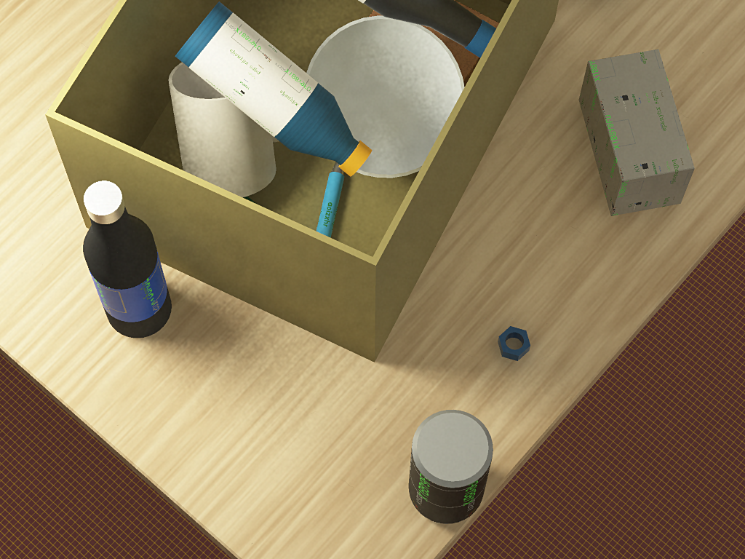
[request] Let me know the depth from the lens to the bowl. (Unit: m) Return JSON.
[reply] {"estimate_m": 1.58}
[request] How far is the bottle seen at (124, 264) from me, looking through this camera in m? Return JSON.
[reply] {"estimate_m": 1.4}
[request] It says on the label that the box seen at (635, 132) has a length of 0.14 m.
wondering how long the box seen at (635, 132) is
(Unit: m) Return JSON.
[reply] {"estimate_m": 0.14}
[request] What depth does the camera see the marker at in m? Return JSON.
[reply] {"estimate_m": 1.52}
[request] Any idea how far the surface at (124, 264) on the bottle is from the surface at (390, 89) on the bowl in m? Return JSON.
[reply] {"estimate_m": 0.32}
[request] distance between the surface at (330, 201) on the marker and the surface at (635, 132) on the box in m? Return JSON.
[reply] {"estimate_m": 0.28}
